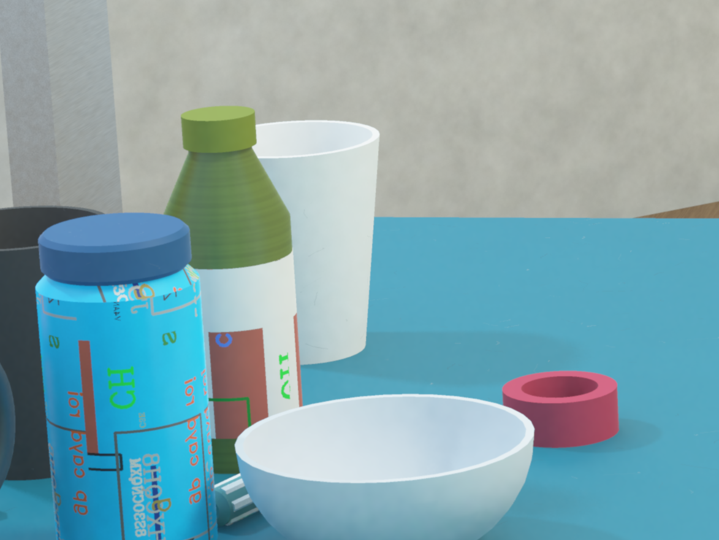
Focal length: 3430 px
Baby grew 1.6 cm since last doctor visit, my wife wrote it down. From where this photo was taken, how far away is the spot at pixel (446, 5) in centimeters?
439
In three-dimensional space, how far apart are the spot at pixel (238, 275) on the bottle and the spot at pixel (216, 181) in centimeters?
4
